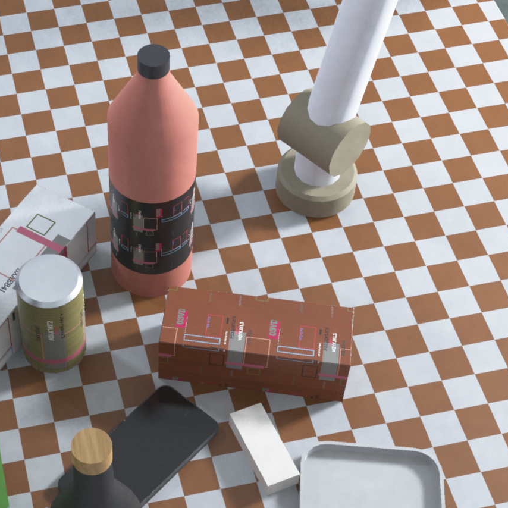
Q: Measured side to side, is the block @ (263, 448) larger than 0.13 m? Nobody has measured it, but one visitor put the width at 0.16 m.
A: Nope.
